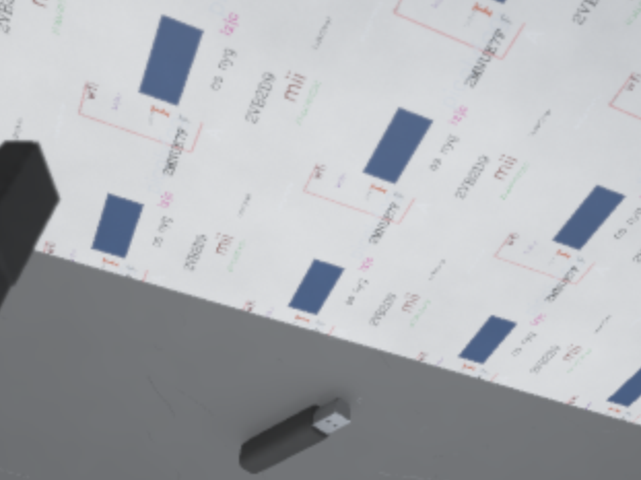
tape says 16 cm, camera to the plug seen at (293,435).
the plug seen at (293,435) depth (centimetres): 16
